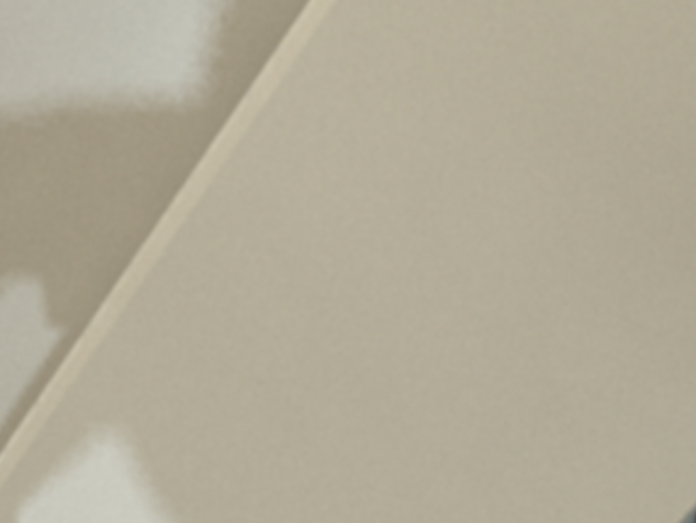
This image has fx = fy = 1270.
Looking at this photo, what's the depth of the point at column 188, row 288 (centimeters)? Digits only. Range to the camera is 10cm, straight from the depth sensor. 10
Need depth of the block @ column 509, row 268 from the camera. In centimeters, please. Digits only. 9.8
